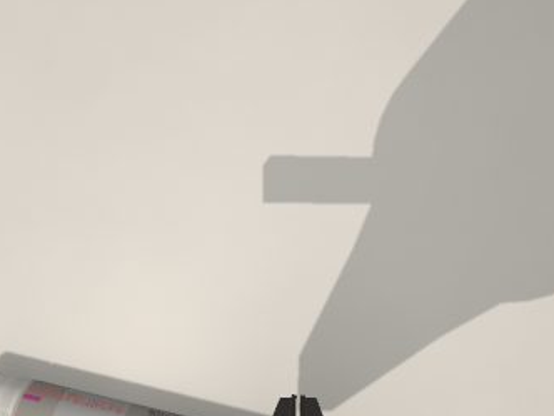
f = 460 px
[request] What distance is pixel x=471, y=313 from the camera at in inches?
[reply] ~5.1 inches
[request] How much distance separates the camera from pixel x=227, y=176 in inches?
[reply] ~5 inches
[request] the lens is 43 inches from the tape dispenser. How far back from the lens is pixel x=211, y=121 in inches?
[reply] ~5 inches
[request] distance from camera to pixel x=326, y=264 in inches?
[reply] ~5.1 inches
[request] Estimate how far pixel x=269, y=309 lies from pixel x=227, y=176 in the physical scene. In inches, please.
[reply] ~1.5 inches
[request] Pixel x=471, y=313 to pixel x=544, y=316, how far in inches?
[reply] ~0.8 inches
